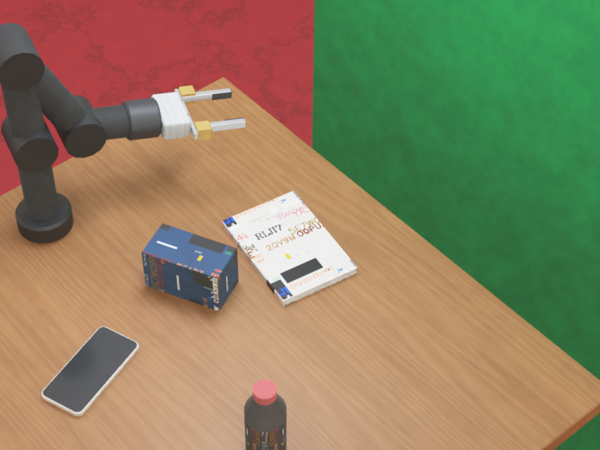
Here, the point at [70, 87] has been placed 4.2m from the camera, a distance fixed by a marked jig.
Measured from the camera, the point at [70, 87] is 4.2m away.
